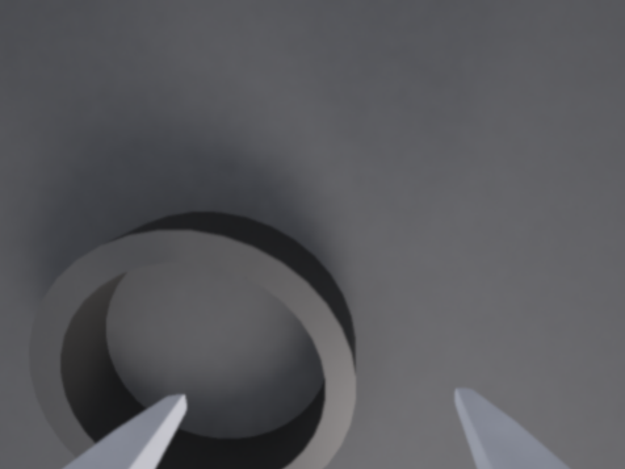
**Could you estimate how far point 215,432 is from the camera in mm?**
Approx. 159 mm

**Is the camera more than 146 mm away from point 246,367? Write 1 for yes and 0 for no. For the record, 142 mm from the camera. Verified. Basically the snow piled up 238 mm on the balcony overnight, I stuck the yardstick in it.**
0

